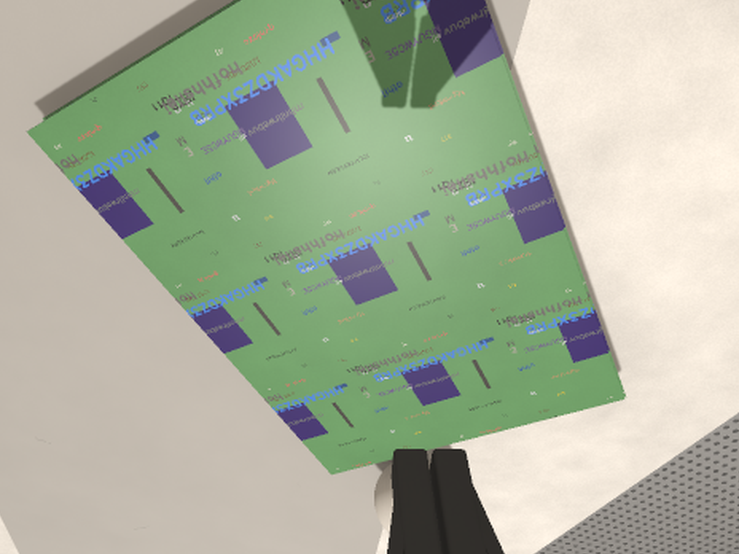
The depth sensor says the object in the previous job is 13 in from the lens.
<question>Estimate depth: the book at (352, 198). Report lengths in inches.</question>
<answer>7.8</answer>
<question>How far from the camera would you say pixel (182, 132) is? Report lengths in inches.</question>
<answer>7.2</answer>
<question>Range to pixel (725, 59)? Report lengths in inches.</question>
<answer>7.3</answer>
